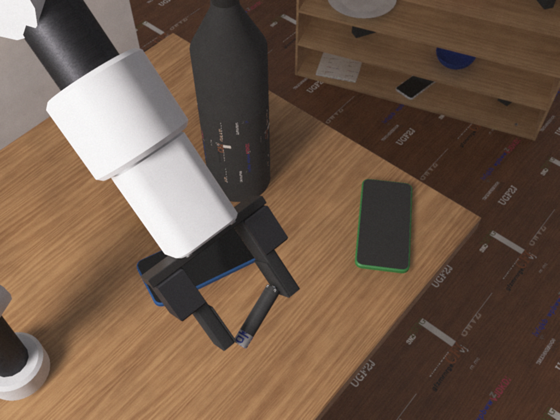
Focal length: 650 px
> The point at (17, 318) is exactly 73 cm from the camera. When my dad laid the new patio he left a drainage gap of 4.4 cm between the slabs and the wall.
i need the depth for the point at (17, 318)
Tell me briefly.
73 cm, as you mentioned.
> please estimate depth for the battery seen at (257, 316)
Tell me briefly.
39.7 cm from the camera.
